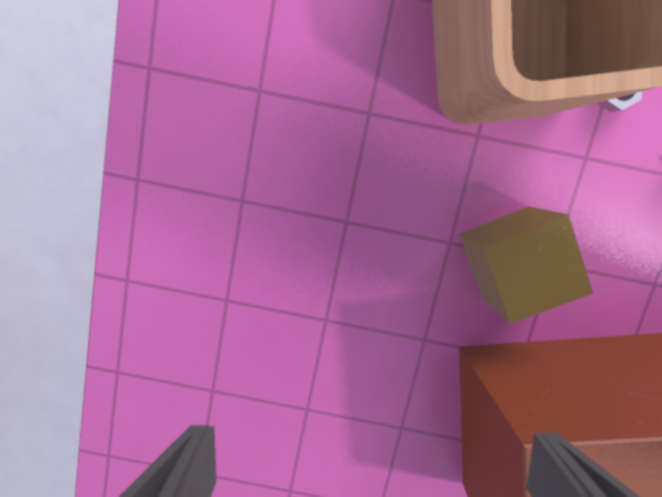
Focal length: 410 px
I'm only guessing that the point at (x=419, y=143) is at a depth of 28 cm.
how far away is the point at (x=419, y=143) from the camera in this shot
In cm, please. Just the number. 20.6
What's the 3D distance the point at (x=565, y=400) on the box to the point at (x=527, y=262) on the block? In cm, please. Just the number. 5.8
